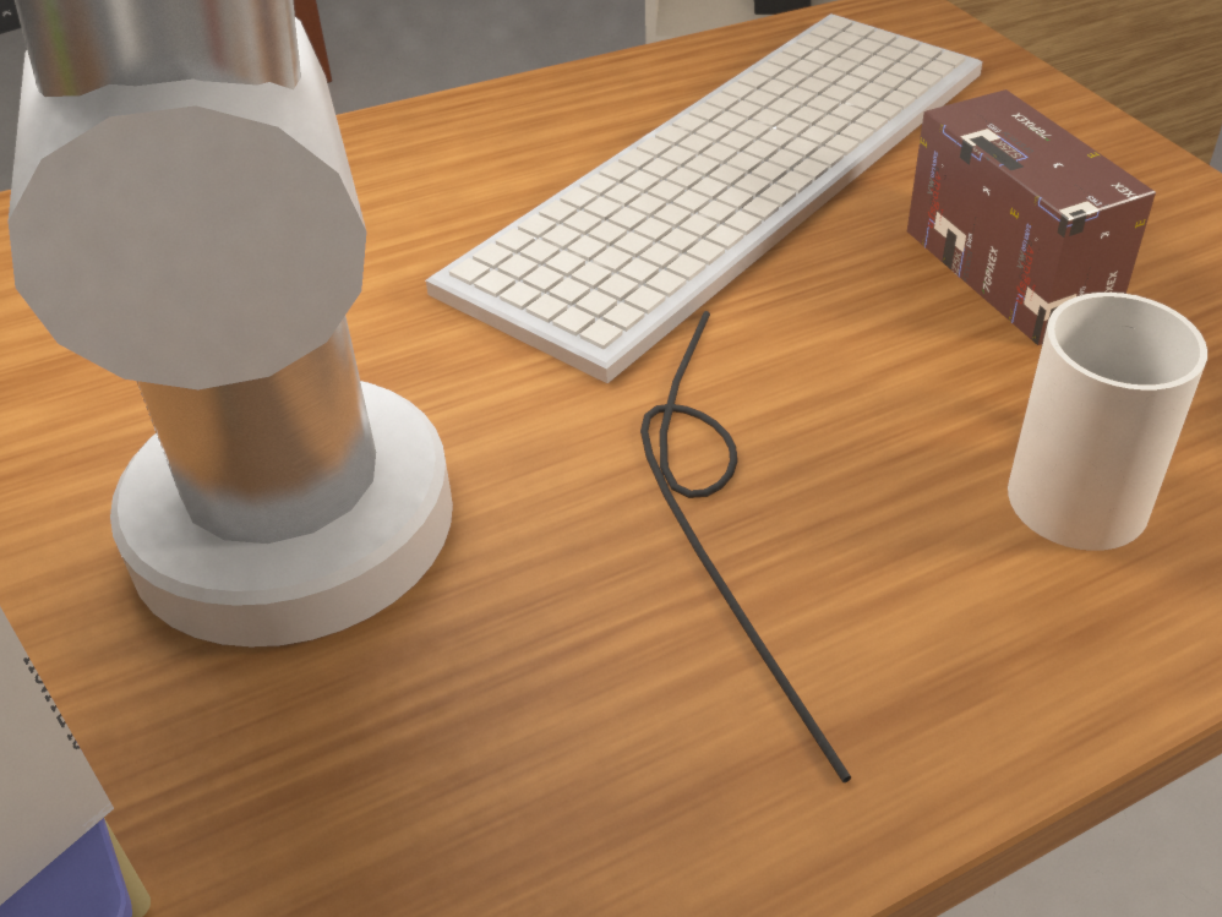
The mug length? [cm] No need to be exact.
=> 12 centimetres
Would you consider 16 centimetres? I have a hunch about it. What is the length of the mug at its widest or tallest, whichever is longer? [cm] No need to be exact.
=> 12 centimetres
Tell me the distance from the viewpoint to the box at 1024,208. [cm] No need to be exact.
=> 67 centimetres
